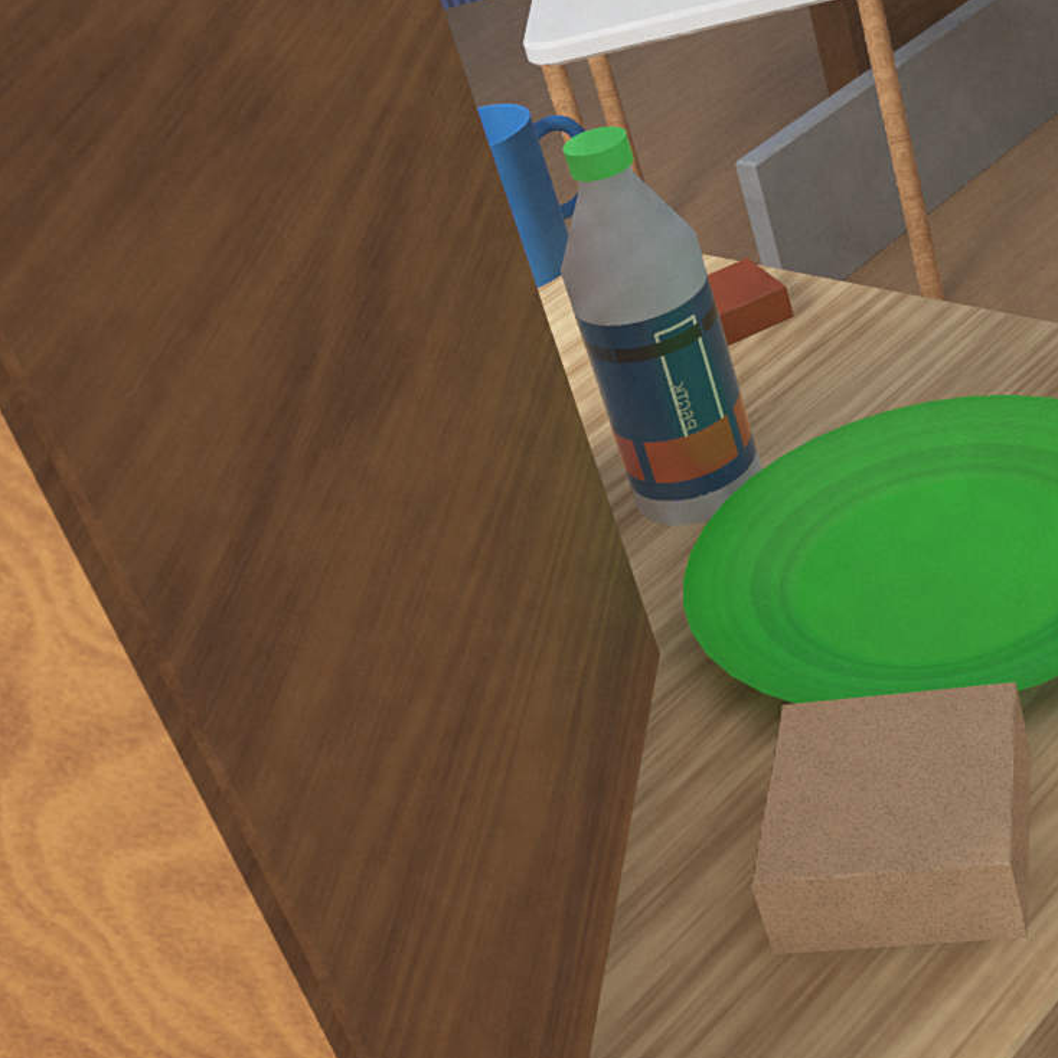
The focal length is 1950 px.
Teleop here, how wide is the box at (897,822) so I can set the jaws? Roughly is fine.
~10 centimeters
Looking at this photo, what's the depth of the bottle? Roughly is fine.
~91 centimeters
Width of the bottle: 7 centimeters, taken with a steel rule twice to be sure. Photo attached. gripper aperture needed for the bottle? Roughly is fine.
7 centimeters
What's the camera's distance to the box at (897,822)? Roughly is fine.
~75 centimeters
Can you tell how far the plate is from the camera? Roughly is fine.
~95 centimeters
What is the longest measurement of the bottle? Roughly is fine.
~21 centimeters
